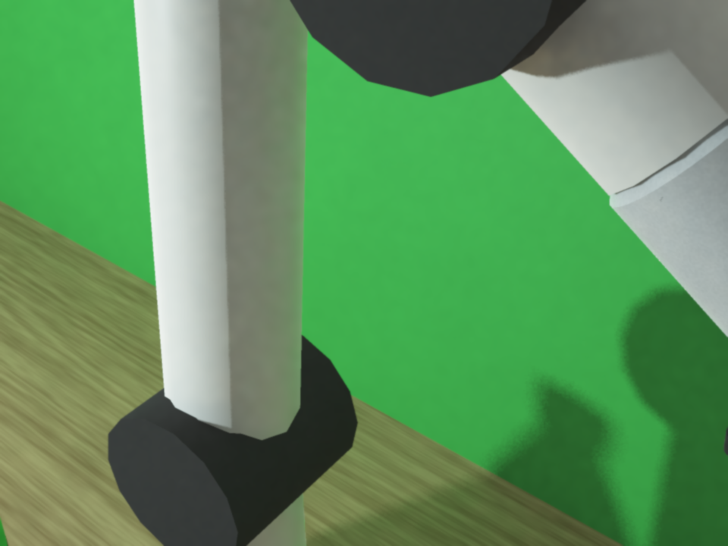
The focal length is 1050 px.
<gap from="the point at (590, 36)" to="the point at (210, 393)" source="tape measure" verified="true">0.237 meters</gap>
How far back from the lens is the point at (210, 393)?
0.401 meters
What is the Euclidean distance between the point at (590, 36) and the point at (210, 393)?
0.237 meters
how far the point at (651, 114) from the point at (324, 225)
0.518 meters
